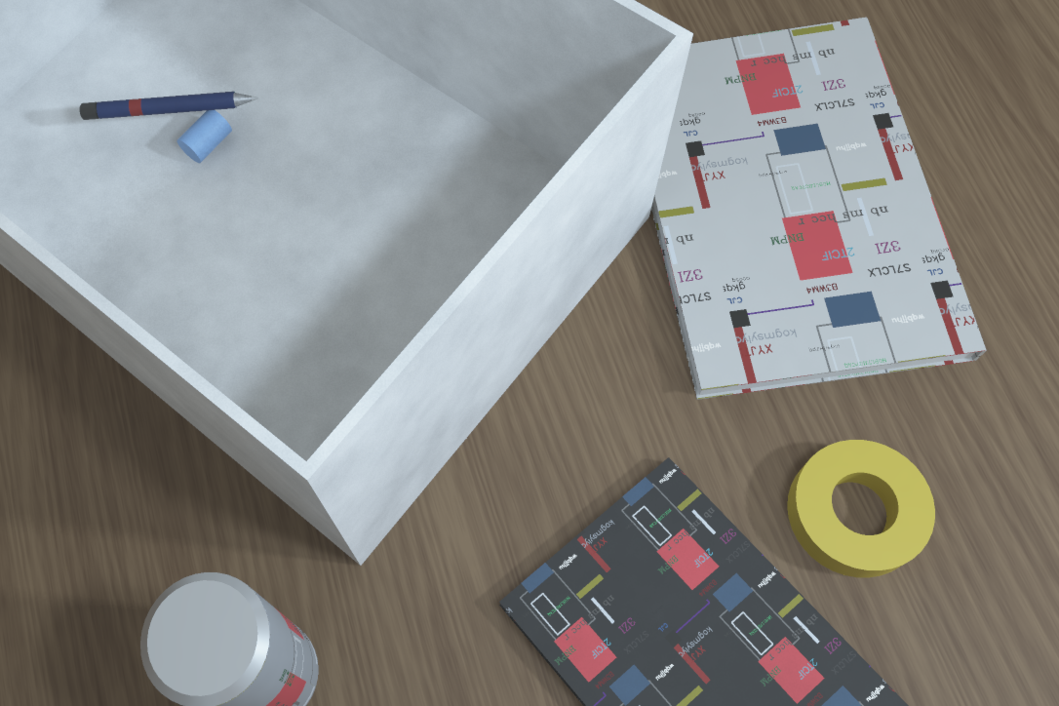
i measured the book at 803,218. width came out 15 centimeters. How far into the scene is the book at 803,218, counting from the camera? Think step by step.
Actual size = 15.0 cm (from the question)
Endpoints: (659, 243), (925, 180)
Size in the image = √((925 - 659)² + (243 - 180)²) = 273 px
Focal length ≈ 1110 px
Depth = focal length × actual size / size in the image = 1110 × 15.0 / 273 = 61.0 cm
